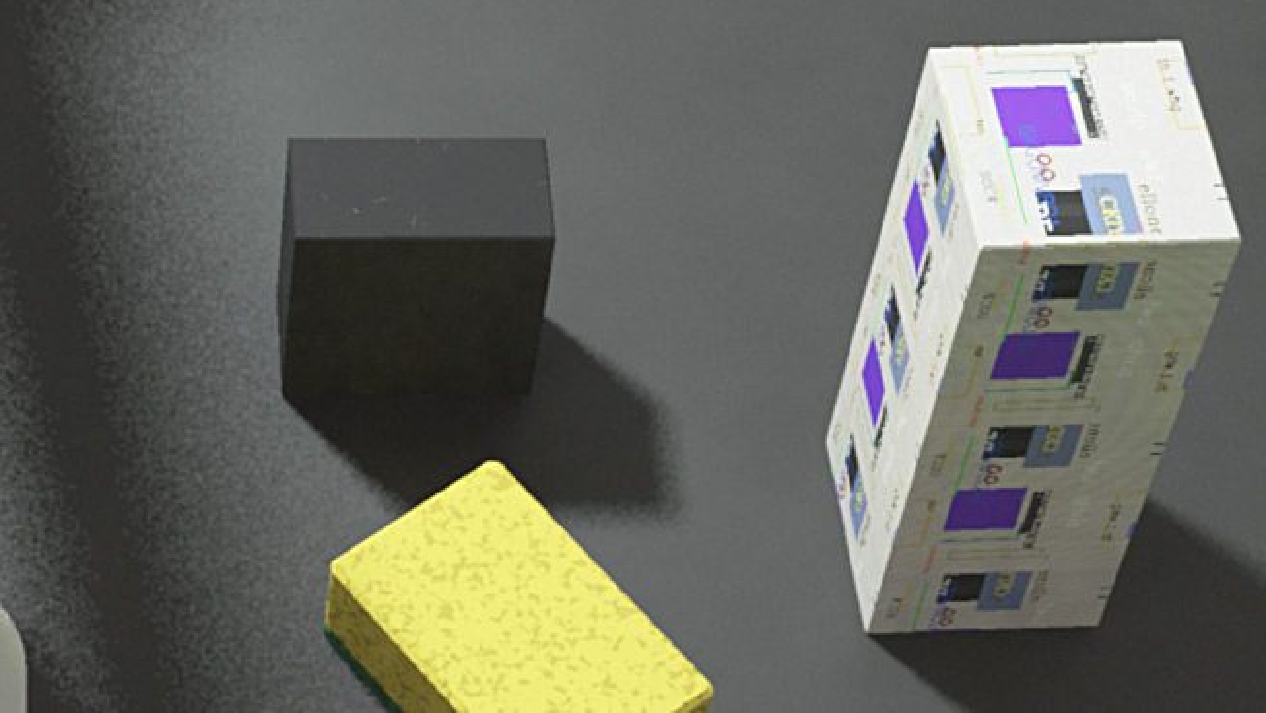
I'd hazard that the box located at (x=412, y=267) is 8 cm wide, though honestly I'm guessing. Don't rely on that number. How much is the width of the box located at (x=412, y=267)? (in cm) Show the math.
Depth: about 120.8 cm
Opposite edges: (278, 267), (550, 267)
Size in pixels = 550 - 278 = 272 px
Focal length: about 3970 px
Real size = depth * size in pixels / focal length = 120.8 * 272 / 3970 = 8.3 cm
